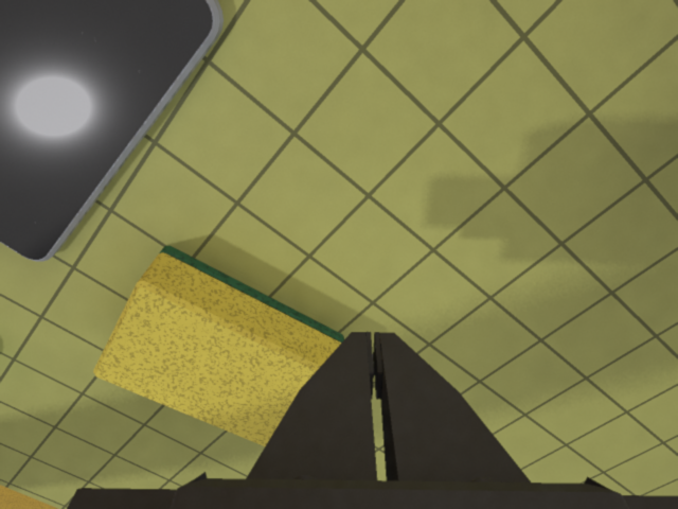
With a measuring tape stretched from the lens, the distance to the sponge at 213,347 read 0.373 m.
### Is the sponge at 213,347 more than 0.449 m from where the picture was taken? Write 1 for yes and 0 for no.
0

